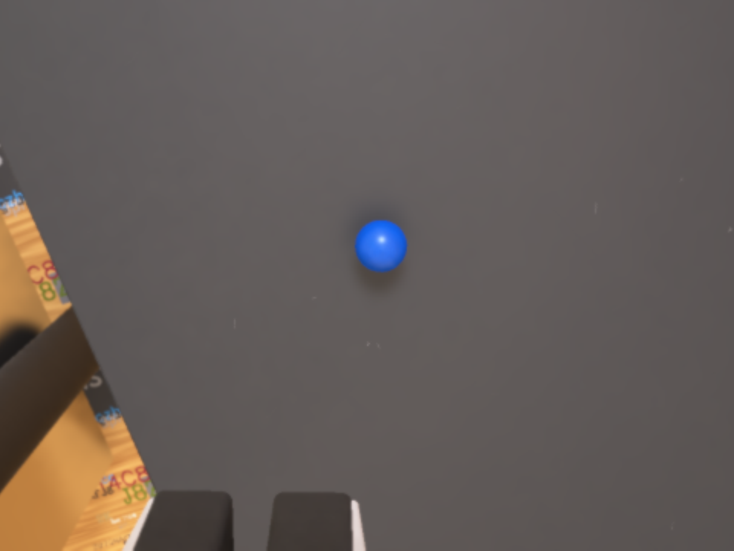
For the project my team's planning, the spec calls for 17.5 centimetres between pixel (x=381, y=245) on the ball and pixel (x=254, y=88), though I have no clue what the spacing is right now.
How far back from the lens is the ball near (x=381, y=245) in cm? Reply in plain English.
Close to 35.3 centimetres.
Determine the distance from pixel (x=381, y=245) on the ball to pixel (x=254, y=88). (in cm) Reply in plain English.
Around 9.9 centimetres.
